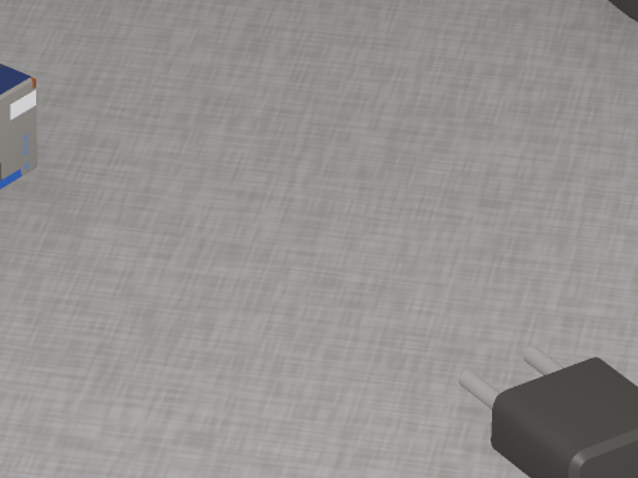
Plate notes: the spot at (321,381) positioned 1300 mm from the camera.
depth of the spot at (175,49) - 1461 mm.
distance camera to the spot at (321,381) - 1300 mm.
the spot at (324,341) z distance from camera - 1318 mm.
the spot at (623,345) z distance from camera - 1319 mm.
